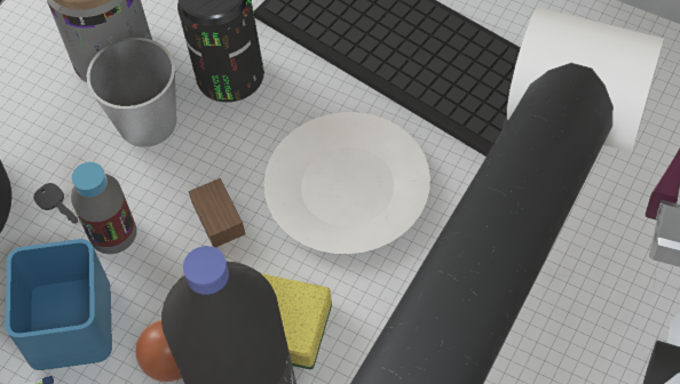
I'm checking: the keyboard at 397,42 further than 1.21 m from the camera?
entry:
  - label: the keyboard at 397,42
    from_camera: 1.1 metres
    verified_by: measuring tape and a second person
no
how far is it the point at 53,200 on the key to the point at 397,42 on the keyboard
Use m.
0.322 m
